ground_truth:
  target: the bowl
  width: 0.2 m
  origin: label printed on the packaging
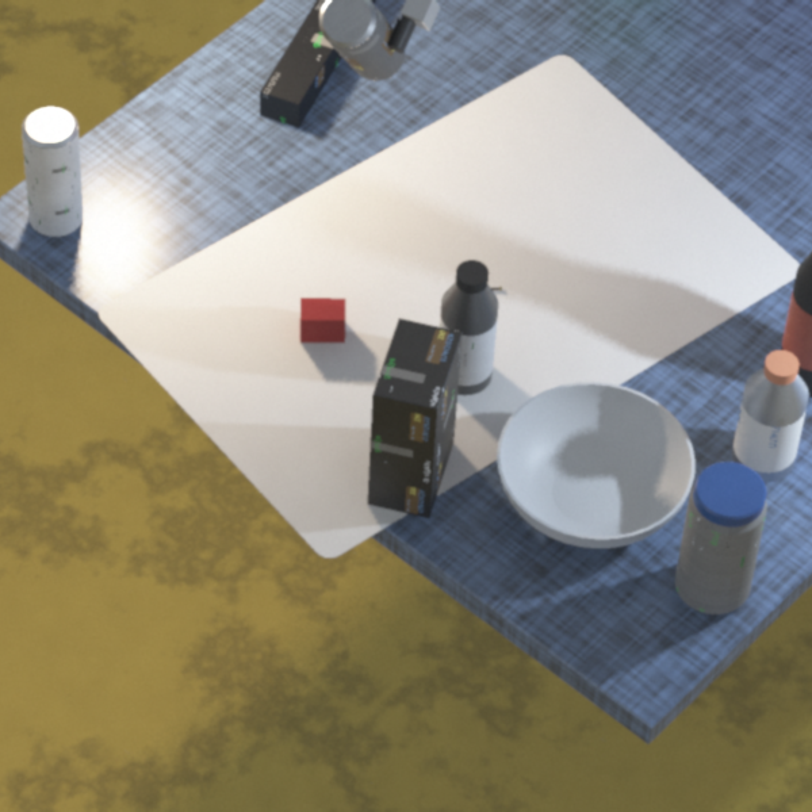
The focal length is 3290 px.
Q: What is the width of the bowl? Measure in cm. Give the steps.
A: Real size = 20.0 cm (as stated)
There's nothing to calculate: the width is 20.0 cm.
